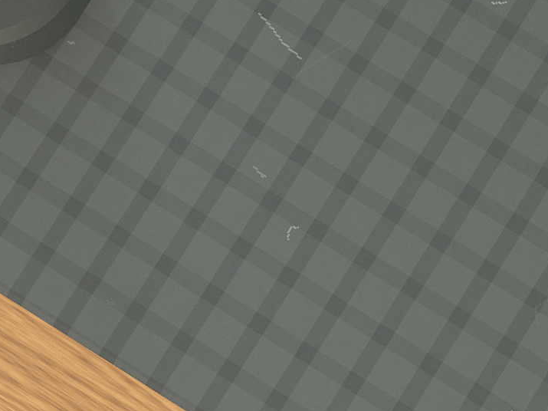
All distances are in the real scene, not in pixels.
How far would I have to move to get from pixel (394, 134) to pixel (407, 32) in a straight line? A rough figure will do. approximately 0.04 m
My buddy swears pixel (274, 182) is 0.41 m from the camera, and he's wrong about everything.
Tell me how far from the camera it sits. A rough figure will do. approximately 0.68 m
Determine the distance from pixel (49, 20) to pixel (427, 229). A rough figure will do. approximately 0.14 m
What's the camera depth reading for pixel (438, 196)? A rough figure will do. approximately 0.68 m
